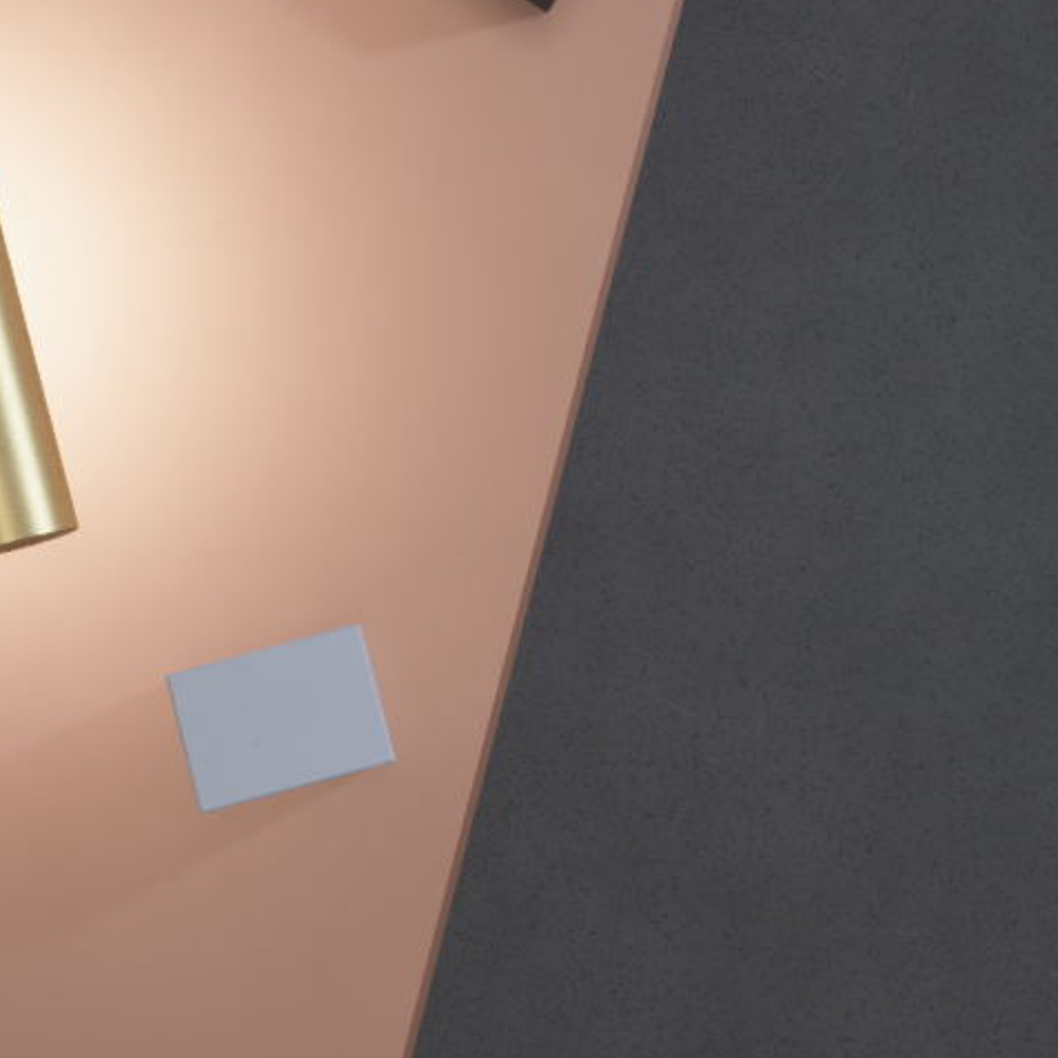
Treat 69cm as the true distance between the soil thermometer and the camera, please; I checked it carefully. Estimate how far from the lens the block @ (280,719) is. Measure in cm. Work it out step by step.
Actual size ≈ 3.9 cm
Edges: (183, 744), (376, 692)
Size in pixels = √((376 - 183)² + (744 - 692)²) = 200 px
Focal length ≈ 2800 px
Distance from the camera = focal length · actual size / size in pixels = 2800 · 3.9 / 200 = 54.6 cm
